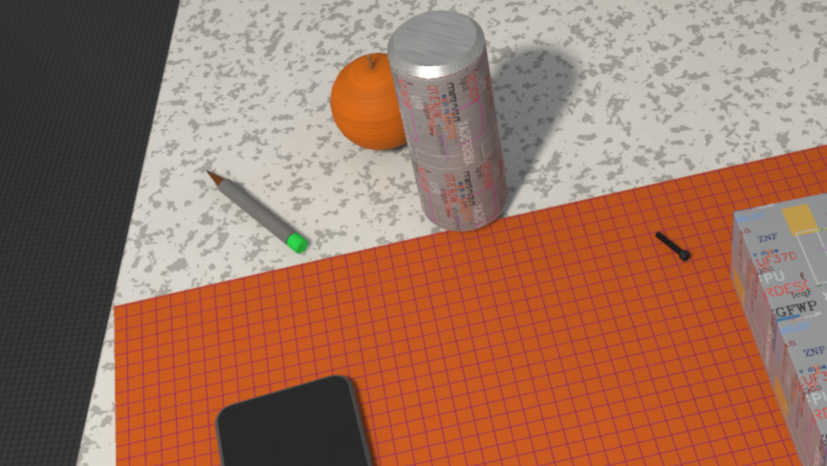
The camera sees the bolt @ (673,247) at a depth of 30 inches.
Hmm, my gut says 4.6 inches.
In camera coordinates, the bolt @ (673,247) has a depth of 30 inches.
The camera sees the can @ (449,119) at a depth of 28.3 inches.
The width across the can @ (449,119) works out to 2 inches.
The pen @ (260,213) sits 32 inches from the camera.
